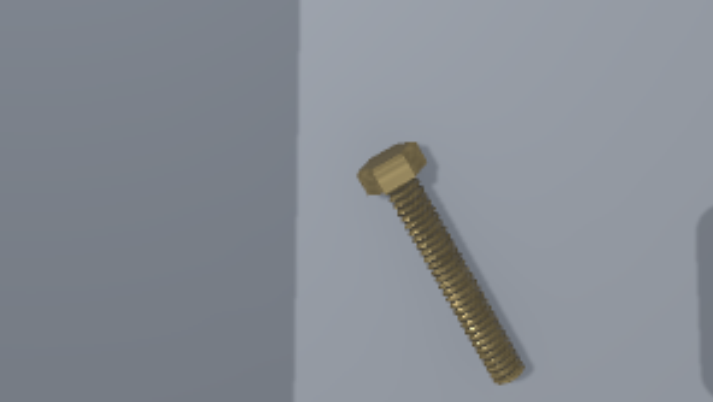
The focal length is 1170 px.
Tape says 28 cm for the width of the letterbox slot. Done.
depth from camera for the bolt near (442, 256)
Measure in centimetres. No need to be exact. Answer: 15 cm
